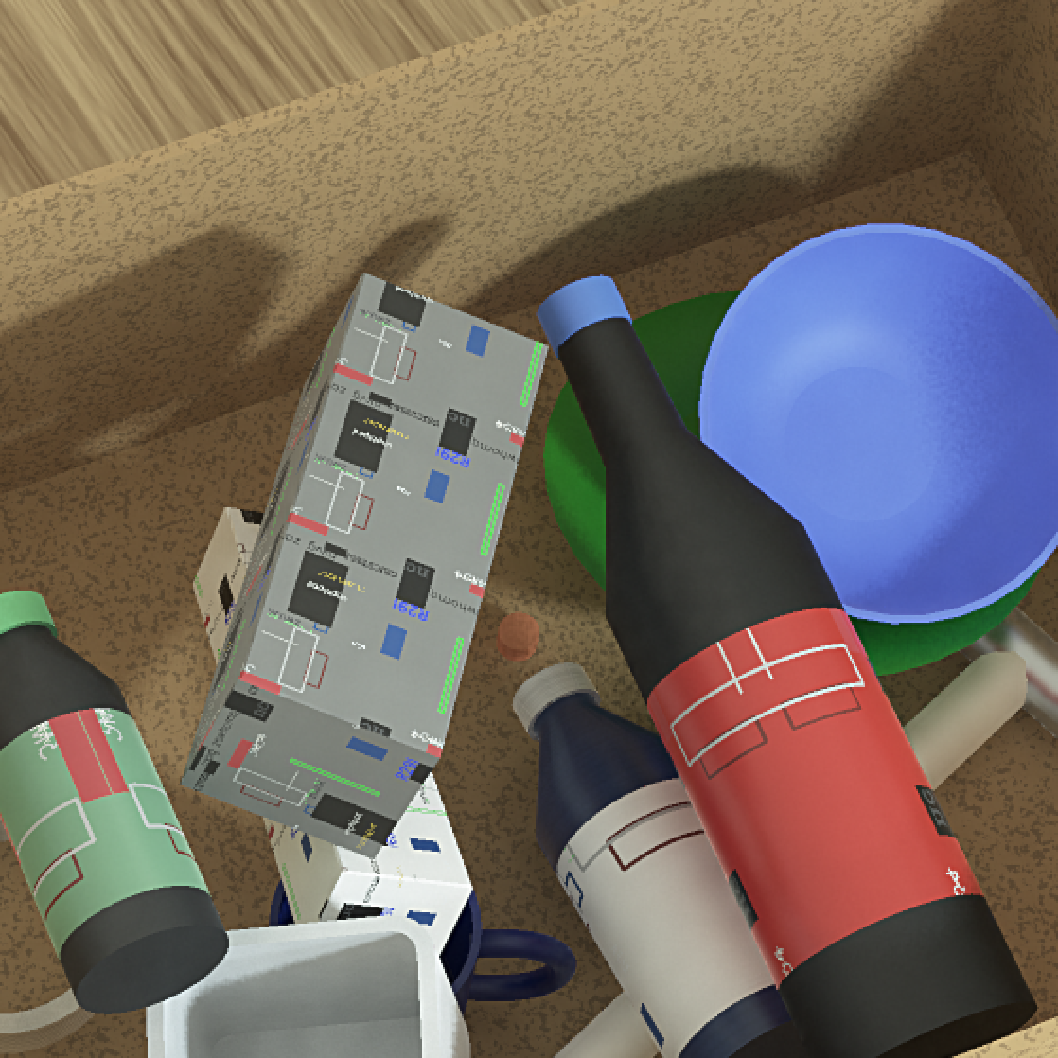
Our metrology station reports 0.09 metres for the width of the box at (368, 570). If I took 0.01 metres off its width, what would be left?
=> 0.08 metres
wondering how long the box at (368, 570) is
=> 0.22 metres
